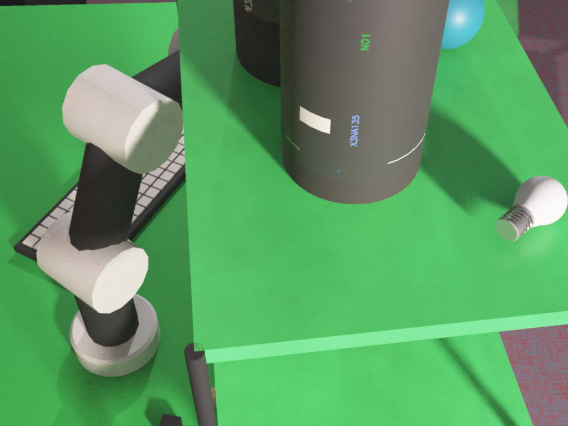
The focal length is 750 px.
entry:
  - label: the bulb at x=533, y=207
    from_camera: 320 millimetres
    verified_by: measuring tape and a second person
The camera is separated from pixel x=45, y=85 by 1267 millimetres.
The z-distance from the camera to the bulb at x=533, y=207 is 320 millimetres.
